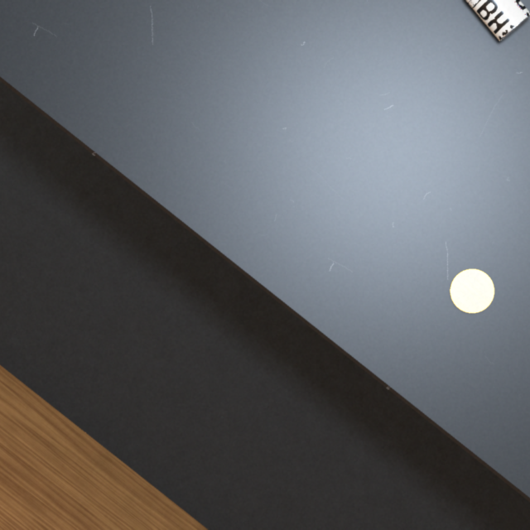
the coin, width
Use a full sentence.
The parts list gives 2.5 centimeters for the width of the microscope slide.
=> In reality, the coin is 2.3 centimeters wide.
